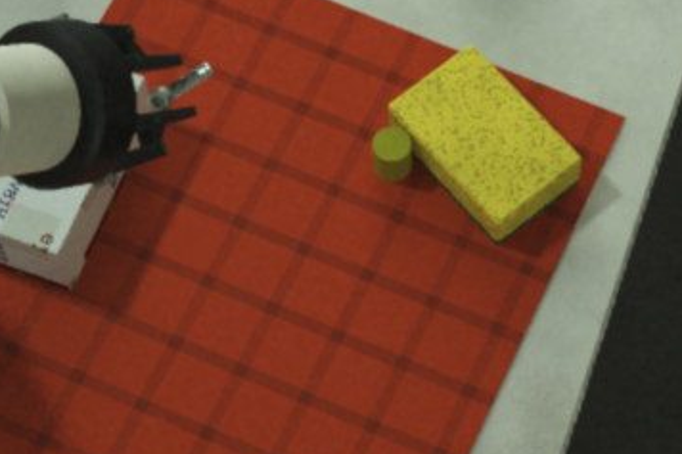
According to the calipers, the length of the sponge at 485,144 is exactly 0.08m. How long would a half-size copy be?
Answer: 0.04m
